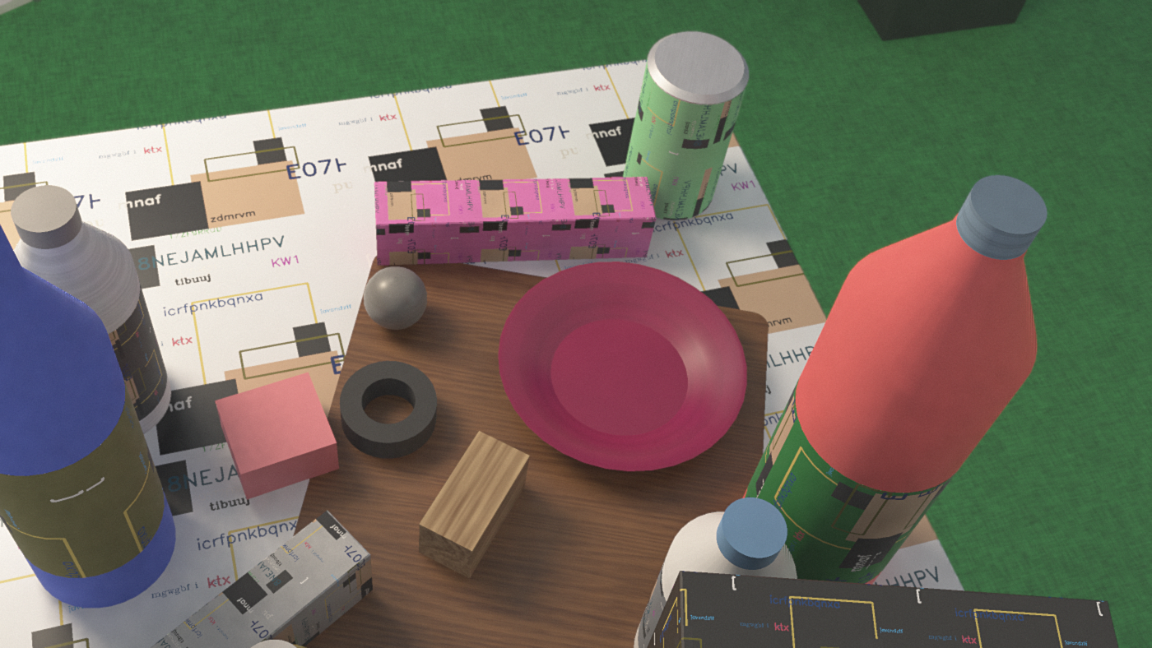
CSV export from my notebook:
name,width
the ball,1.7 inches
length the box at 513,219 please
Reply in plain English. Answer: 8 inches.
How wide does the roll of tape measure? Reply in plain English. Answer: 2.5 inches wide.
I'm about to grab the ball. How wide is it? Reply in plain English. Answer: According to the information above, 1.7 inches.
